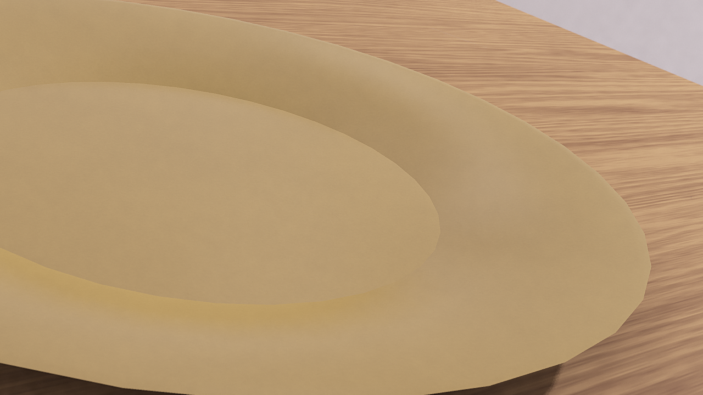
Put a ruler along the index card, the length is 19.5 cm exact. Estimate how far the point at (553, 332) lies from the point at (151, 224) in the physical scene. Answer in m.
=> Around 0.087 m, point to point.
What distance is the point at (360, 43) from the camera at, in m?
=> It's about 0.41 m away.
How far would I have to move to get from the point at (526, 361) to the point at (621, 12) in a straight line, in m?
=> Around 3.189 m.
